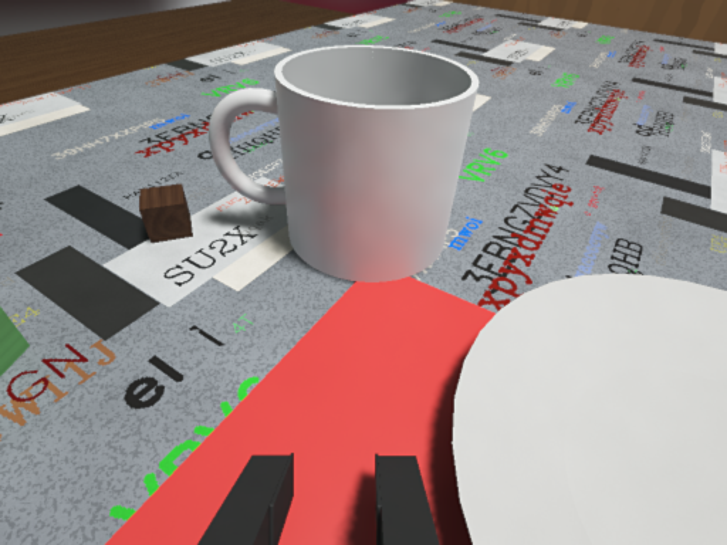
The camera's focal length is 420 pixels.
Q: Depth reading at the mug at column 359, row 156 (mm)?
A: 169 mm.
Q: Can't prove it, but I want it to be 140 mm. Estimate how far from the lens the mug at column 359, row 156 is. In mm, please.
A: 169 mm.
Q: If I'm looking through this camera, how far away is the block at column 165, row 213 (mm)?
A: 223 mm.
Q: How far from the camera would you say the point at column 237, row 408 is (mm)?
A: 158 mm.
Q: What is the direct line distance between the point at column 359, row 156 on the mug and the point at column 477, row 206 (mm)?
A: 131 mm.
